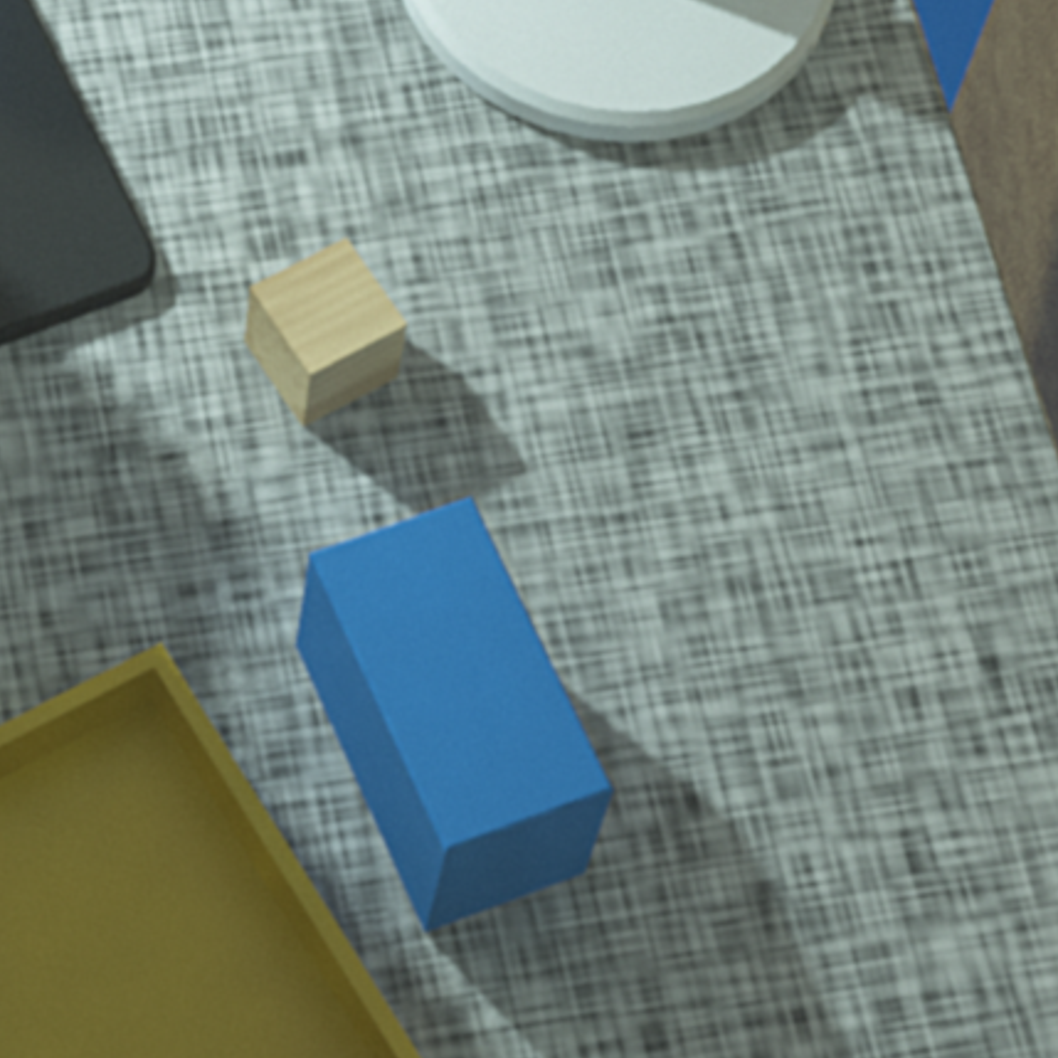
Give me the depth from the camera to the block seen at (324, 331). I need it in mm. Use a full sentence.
In camera coordinates, the block seen at (324, 331) has a depth of 1044 millimeters.
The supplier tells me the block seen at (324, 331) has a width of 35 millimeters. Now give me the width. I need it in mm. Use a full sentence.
The physical width of the block seen at (324, 331) comes out to 35 millimeters.
